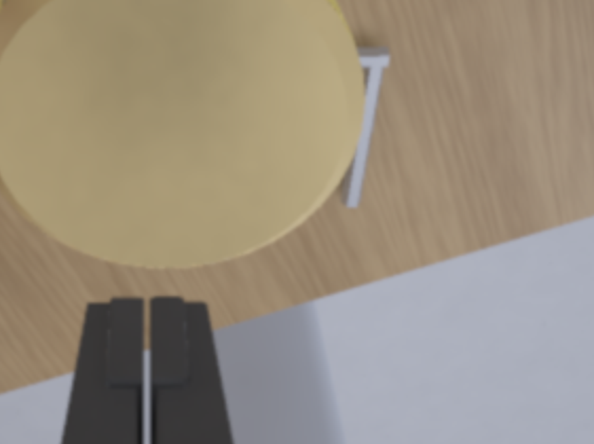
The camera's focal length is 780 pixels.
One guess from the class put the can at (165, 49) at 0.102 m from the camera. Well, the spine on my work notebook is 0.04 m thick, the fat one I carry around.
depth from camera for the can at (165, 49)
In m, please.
Approx. 0.129 m

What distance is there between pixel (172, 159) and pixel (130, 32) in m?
Approx. 0.027 m

